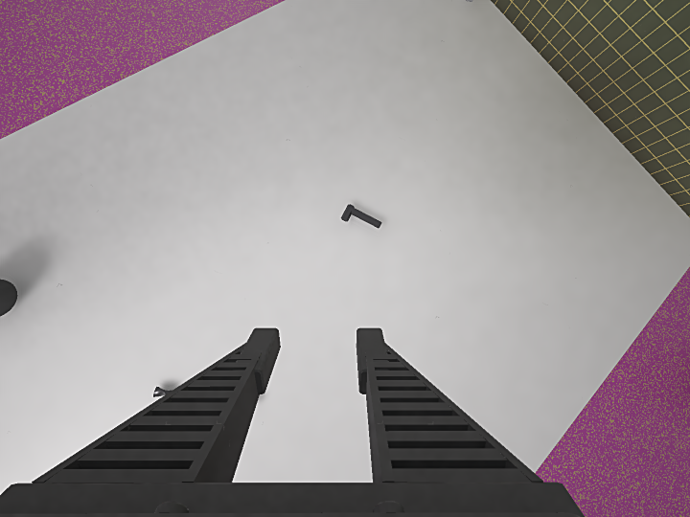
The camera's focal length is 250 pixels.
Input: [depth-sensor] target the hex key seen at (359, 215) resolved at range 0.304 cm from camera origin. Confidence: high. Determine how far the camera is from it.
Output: I think there's been a mix-up: it looks like 0.304 meters, not 0.304 cm.
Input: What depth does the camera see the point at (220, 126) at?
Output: 0.307 meters
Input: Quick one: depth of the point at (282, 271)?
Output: 0.288 meters
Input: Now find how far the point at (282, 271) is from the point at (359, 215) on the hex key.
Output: 0.113 meters
